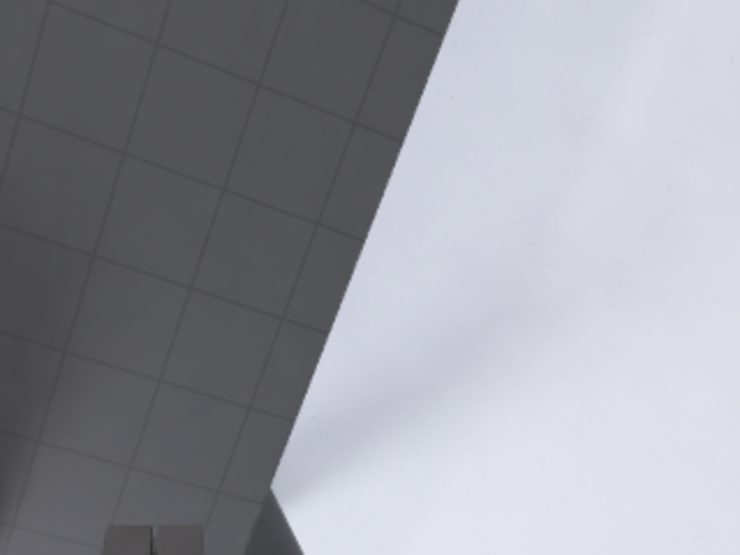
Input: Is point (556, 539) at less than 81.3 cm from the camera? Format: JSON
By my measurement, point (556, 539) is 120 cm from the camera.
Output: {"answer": false}
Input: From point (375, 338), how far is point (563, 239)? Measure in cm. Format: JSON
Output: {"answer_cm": 30.4}
